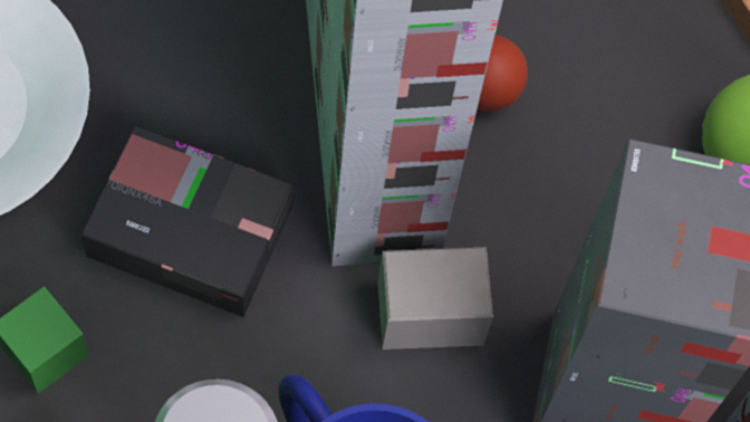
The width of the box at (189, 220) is 9 cm.
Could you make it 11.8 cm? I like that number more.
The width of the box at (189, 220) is 9 cm.
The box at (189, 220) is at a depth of 87 cm.
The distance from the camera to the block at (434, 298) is 84.1 cm.
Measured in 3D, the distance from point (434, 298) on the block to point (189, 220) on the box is 12.8 cm.
